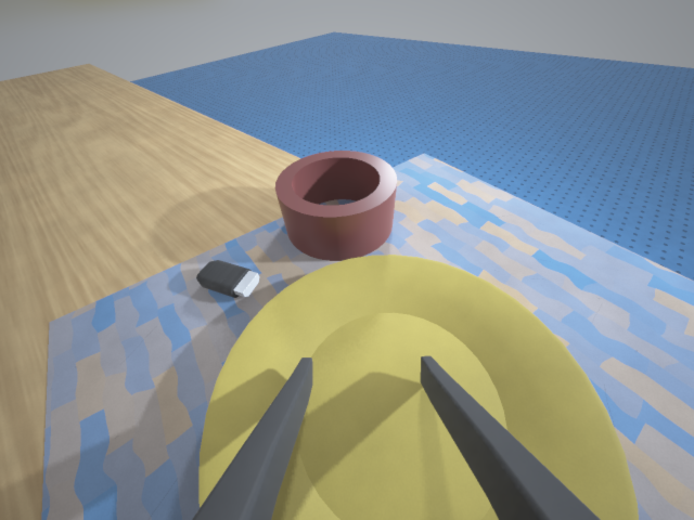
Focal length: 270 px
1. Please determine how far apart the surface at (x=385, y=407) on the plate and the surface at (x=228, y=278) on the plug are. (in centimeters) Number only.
14.4
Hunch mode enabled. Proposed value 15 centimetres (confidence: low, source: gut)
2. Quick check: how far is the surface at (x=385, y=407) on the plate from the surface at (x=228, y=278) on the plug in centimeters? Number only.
14.4
